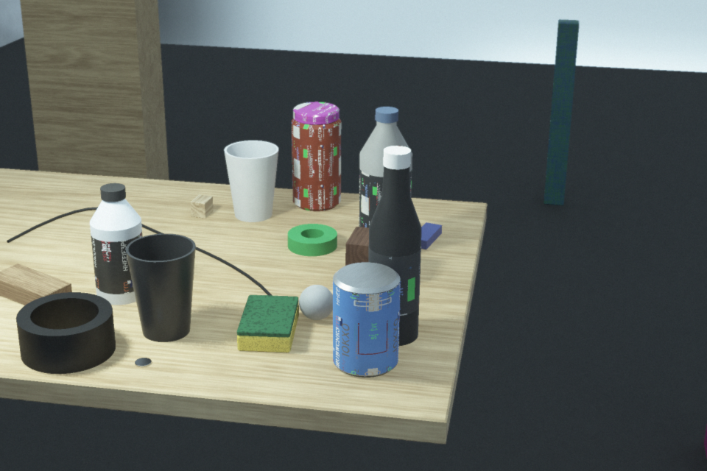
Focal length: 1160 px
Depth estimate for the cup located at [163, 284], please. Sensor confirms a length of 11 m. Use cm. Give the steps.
11 m can't be right, so I'll go by the picture.
Physical size: about 12.8 cm
Edges: (160, 233), (160, 341)
Apparent size = 341 - 233 = 108 px
Distance from the camera = focal length * physical size / apparent size = 1160 * 12.8 / 108 = 137.5 cm
